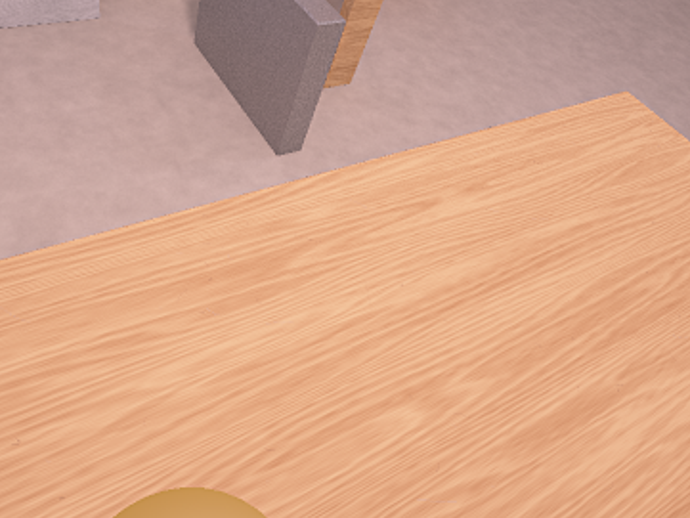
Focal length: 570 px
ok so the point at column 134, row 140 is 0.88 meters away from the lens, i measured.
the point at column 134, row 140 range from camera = 0.88 meters
